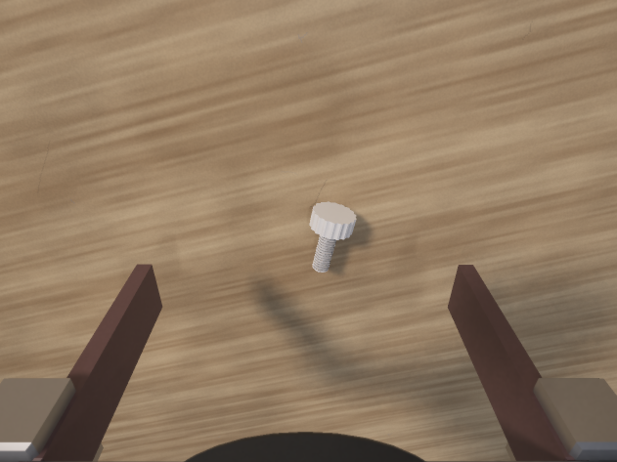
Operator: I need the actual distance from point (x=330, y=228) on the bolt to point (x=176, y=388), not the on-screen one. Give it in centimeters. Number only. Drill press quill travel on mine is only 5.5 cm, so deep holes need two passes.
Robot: 15.3
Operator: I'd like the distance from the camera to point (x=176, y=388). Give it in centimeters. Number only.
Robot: 23.7
